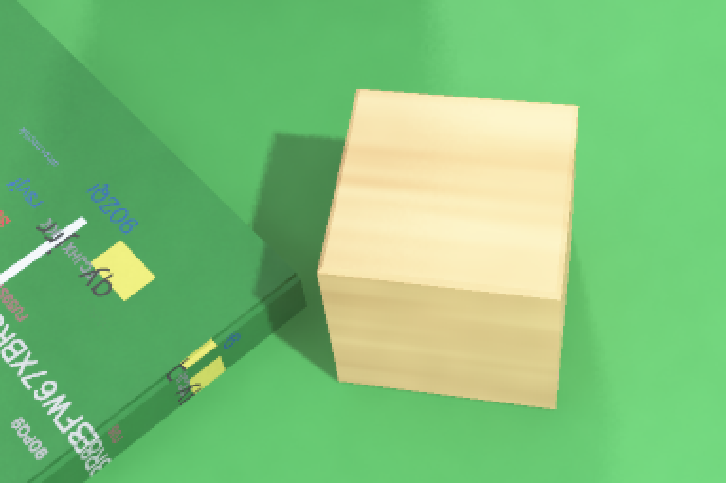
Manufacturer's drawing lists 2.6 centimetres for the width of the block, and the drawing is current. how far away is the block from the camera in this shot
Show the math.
Actual span ≈ 2.6 cm, as given
Edges: (326, 236), (568, 257)
Apparent span = √((568 − 326)² + (257 − 236)²) = 243 px
Focal length ≈ 1410 px
Distance = focal length × actual span / apparent span = 1410 × 2.6 / 243 = 15.1 cm
